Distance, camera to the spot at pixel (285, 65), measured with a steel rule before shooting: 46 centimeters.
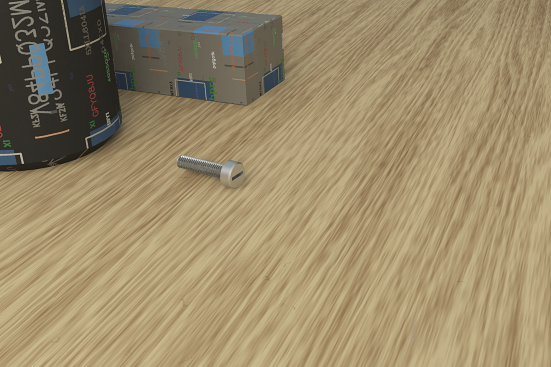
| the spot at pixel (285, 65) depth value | 46 centimeters |
